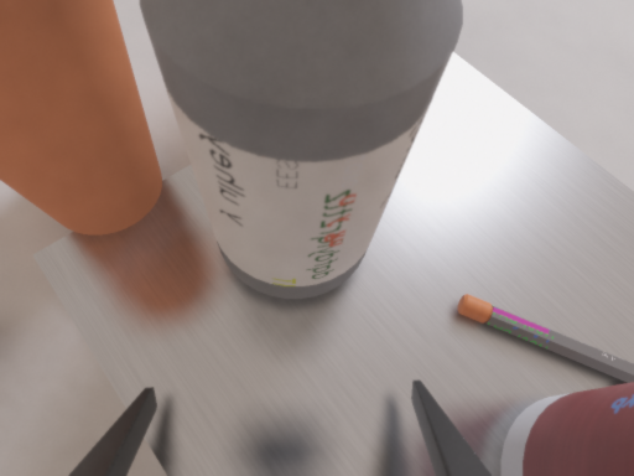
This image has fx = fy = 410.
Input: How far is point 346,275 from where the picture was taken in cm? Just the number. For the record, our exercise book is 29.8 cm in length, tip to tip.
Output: 16.5
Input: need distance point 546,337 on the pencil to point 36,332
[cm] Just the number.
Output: 19.4
